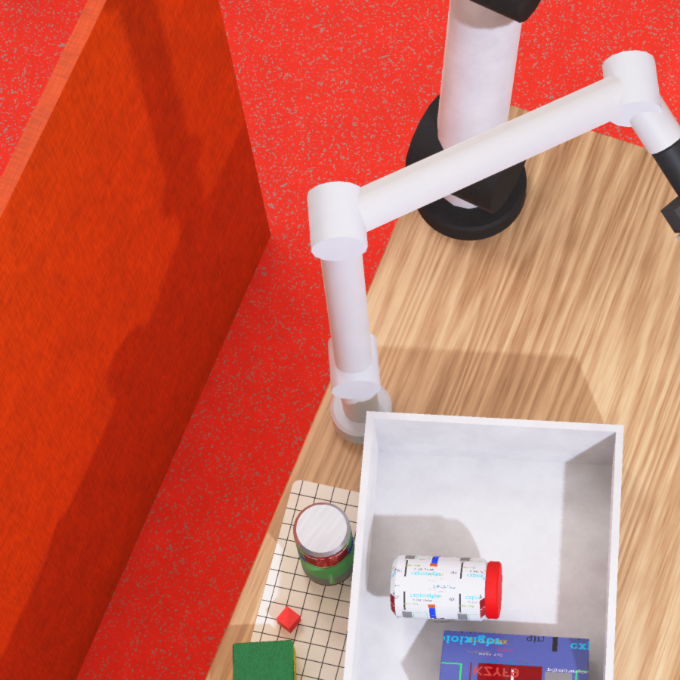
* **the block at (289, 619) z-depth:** 2.81m.
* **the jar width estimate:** 0.07m.
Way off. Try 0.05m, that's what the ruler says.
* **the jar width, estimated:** 0.05m.
